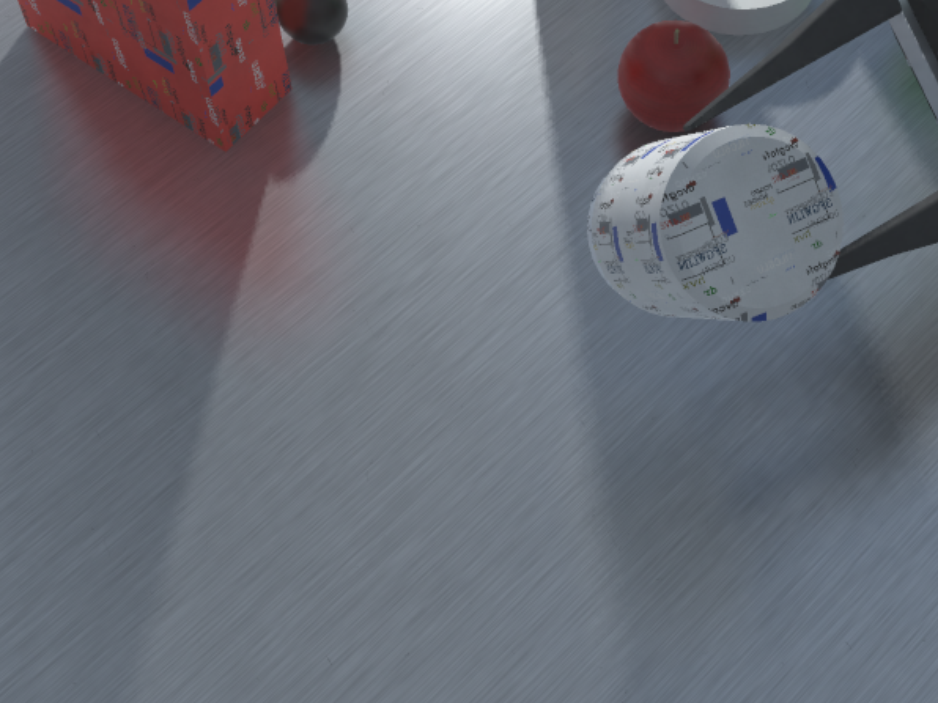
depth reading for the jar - 790 mm
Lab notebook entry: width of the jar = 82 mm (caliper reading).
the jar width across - 82 mm
